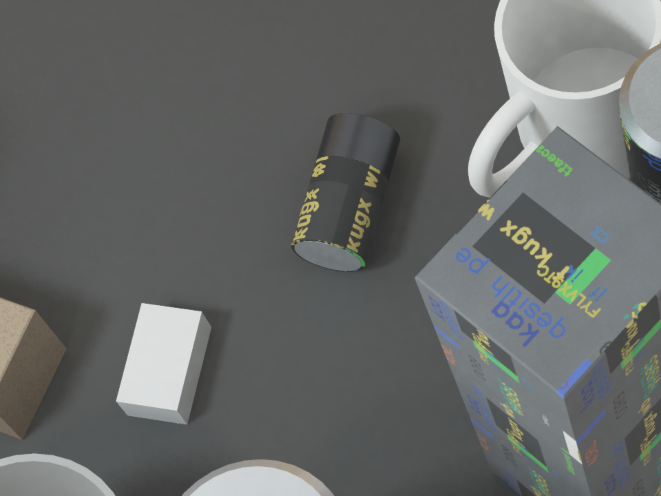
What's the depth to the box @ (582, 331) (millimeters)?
759 mm

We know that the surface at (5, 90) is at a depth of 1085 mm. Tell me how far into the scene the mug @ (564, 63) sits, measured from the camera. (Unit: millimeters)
1033 mm

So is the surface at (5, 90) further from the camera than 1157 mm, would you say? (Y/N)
N

